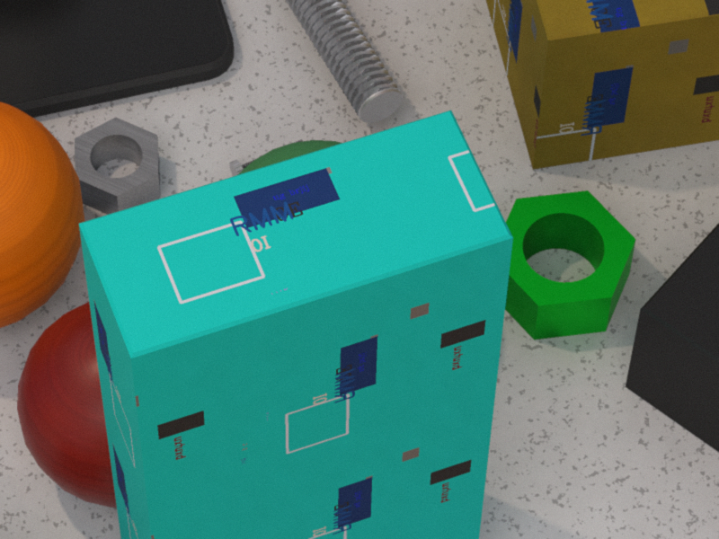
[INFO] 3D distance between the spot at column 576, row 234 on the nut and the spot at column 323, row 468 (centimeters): 17.3
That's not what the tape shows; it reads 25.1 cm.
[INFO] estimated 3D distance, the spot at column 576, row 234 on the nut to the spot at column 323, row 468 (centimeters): 25.1
